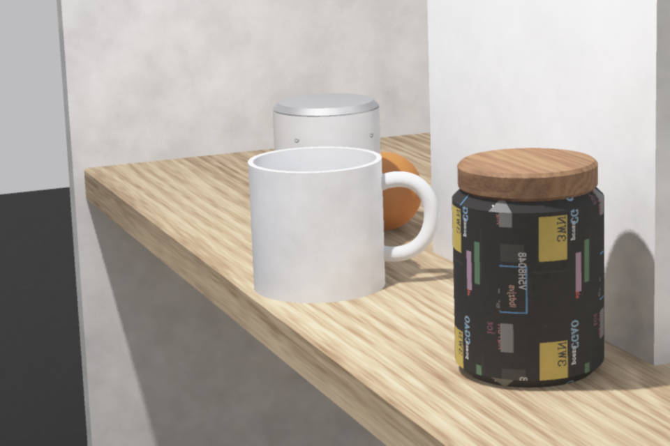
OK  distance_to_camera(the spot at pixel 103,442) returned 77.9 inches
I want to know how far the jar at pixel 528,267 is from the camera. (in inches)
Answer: That's 43.7 inches.
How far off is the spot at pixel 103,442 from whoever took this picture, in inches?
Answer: The depth is 77.9 inches.
